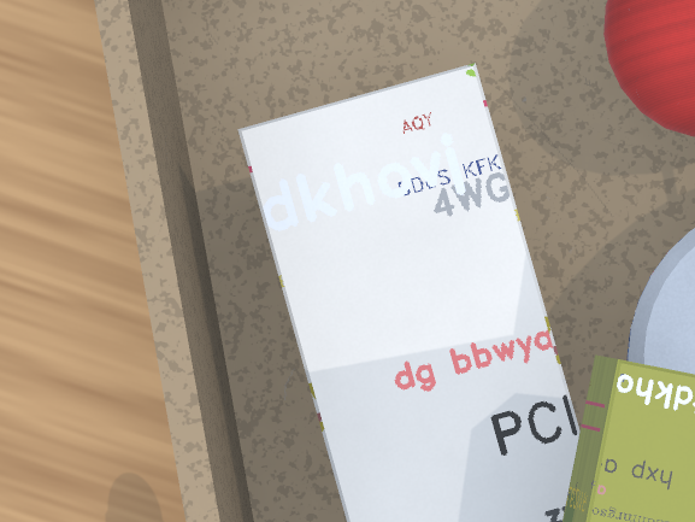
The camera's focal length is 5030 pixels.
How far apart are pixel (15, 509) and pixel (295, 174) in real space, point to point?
0.15 meters

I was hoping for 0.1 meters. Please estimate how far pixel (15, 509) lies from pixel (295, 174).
0.15 meters

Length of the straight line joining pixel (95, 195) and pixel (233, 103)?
0.04 meters

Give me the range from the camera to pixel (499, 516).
1.24 meters

